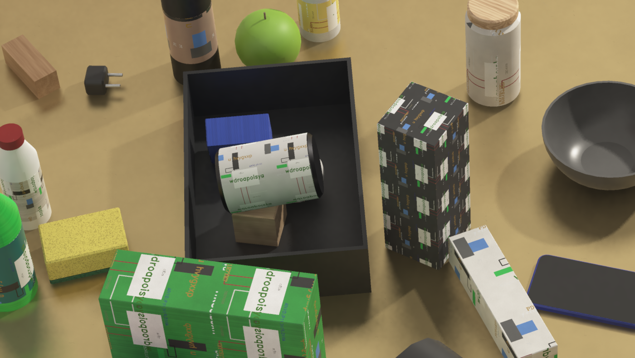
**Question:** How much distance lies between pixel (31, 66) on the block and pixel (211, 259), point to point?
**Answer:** 0.44 metres

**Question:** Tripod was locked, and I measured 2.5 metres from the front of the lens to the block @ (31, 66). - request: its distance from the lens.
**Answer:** 2.5 metres

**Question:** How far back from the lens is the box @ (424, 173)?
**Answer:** 2.17 metres

